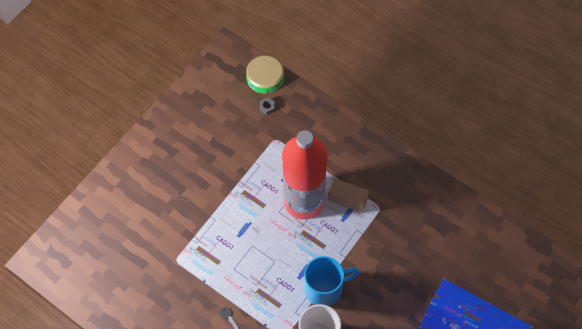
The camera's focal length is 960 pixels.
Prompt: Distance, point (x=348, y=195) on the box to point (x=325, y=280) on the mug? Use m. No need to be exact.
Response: 0.2 metres.

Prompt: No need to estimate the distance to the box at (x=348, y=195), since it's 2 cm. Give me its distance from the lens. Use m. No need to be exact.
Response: I think there's been a mix-up: it looks like 2 metres, not 2 cm.

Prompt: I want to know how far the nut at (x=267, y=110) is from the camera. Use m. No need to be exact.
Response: 2.2 metres.

